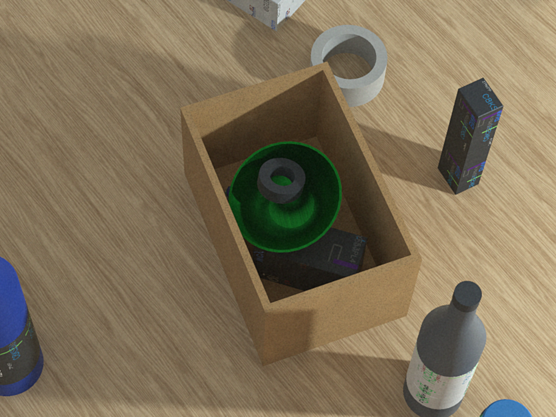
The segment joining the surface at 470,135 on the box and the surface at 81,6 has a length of 2 feet.
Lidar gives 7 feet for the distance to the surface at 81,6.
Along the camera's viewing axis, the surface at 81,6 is 7 feet out.
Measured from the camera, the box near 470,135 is 6 feet away.
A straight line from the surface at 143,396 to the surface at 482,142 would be 2 feet long.
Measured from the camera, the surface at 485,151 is 6 feet away.
